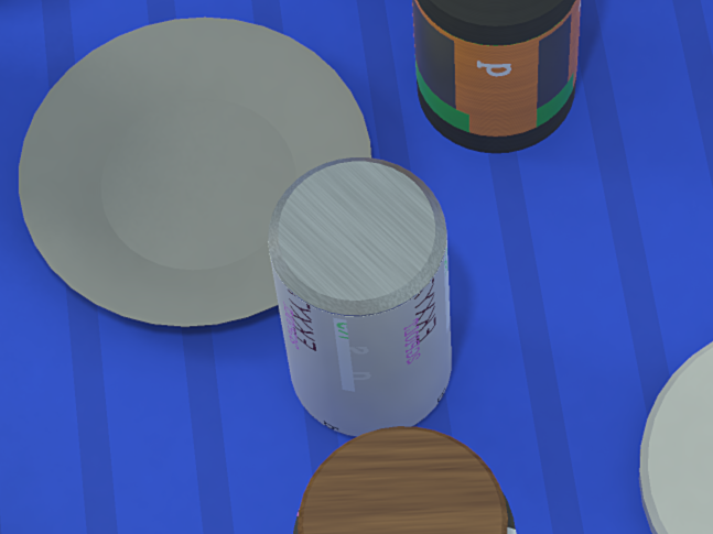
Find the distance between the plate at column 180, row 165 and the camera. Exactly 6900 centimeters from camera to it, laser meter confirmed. It looks closer to 108.6 centimeters, so I'd double-check that 6900 centimeters.
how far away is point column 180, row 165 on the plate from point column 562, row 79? 16.7 centimeters
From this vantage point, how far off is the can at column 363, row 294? 92.2 centimeters
